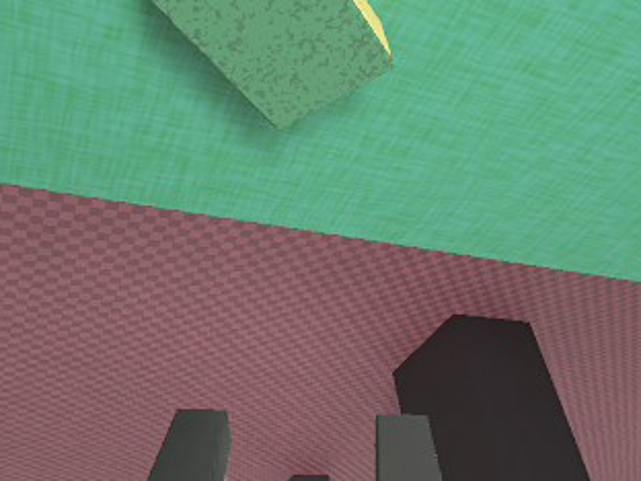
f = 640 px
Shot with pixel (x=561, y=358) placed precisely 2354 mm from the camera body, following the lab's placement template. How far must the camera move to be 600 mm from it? 1754 mm
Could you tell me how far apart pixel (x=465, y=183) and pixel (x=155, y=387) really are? Approximately 1898 mm
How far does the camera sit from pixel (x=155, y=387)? Approximately 2083 mm
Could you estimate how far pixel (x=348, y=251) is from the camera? Approximately 1620 mm
